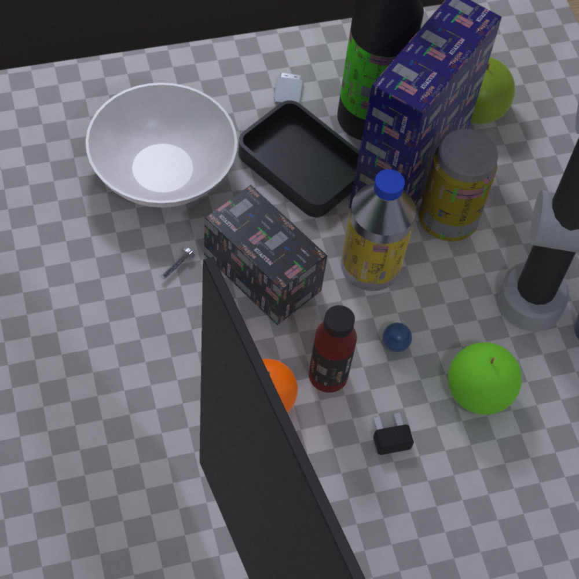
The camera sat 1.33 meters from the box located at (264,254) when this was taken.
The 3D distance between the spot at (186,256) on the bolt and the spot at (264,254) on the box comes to 0.11 meters.
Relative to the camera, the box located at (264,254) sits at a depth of 1.33 meters.
